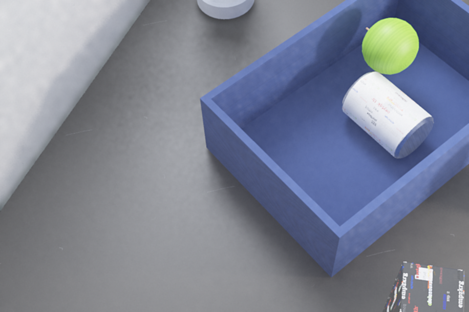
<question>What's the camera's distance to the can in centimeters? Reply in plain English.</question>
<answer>Roughly 96.4cm from the viewpoint.</answer>
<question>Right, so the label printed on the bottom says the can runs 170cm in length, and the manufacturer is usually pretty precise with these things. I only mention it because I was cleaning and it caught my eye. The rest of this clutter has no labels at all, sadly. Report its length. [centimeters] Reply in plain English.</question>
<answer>Roughly 12.6cm. The 170cm figure must have the wrong number or unit.</answer>
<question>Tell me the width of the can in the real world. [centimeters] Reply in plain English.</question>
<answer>Around 7.2cm, I'd say.</answer>
